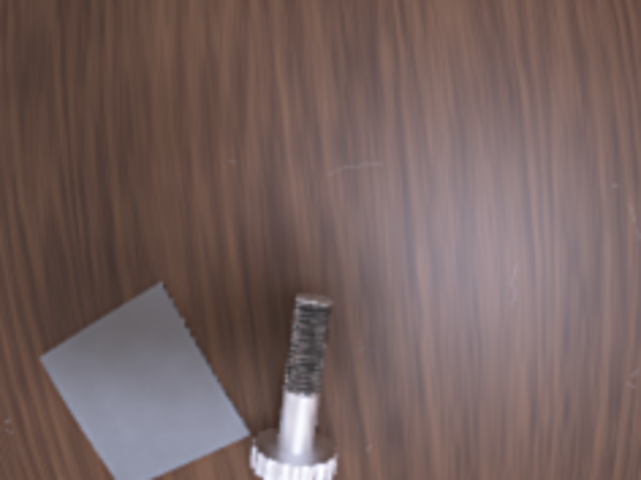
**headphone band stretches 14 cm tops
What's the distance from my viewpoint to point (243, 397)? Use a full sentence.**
Along the camera's viewing axis, point (243, 397) is 23.4 cm out.

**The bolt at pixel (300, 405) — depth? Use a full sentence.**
The bolt at pixel (300, 405) sits 20.5 cm from the camera.

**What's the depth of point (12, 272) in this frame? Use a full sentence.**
The distance from the camera to point (12, 272) is 23.7 cm.

